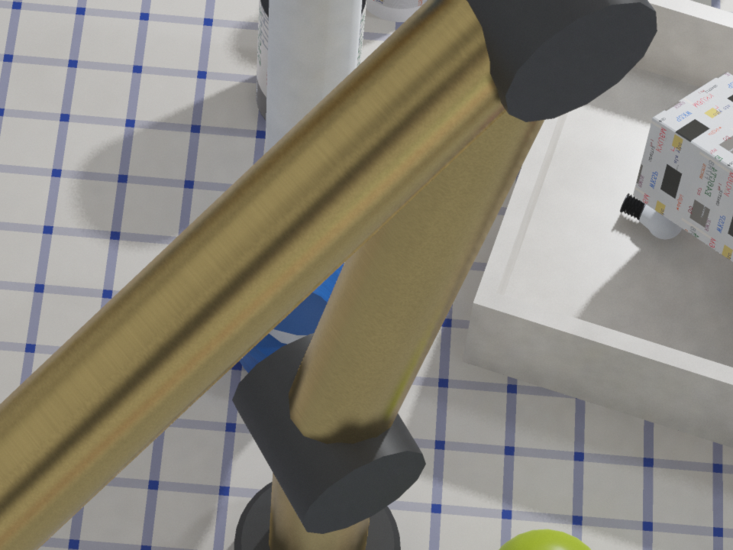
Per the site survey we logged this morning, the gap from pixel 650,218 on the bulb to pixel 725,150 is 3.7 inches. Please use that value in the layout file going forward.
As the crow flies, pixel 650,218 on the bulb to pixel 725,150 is 3.7 inches.
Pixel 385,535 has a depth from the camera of 51.4 inches.
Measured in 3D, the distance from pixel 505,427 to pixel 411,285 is 13.2 inches.
